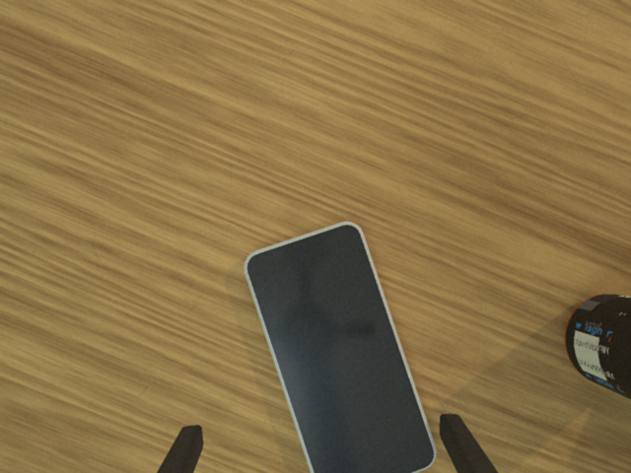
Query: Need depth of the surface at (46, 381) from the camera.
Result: It's 203 mm away.
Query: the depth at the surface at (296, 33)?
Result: Roughly 214 mm from the viewpoint.
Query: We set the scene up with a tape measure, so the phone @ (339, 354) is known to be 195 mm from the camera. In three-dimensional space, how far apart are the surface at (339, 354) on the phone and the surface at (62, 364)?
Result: It comes to 153 mm.
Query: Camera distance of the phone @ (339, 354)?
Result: 195 mm from the camera.
